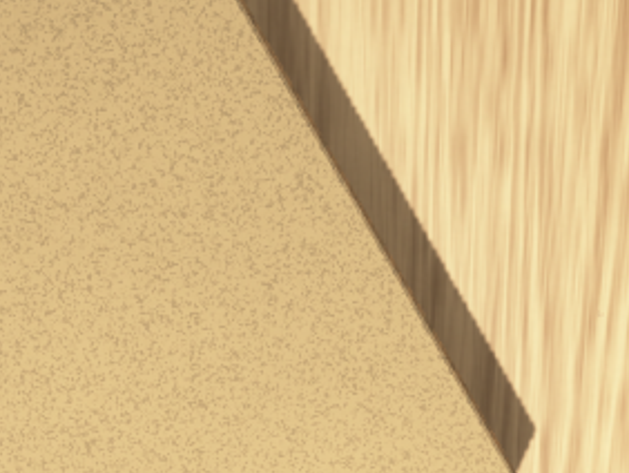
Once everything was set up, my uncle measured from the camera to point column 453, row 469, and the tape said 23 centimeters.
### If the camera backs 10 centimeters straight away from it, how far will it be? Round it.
33 centimeters.

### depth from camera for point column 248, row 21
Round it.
About 21 centimeters.

